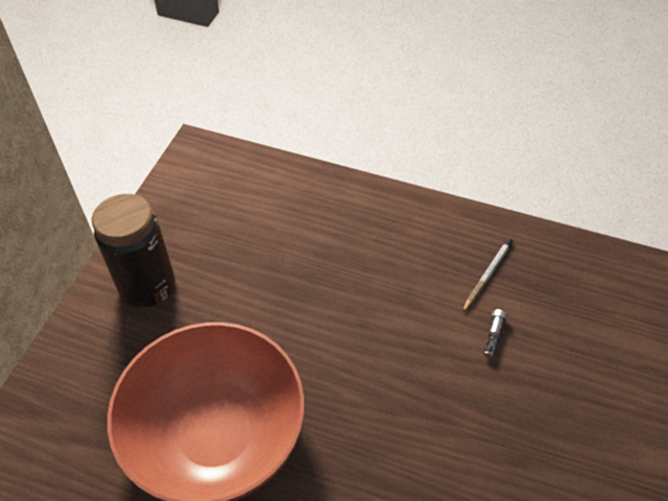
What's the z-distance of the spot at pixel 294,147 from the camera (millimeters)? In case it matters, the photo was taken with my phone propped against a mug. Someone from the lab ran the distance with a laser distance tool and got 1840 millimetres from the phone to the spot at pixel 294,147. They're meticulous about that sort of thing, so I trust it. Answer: 1840 millimetres
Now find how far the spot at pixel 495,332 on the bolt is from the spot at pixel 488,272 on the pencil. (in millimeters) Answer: 78 millimetres
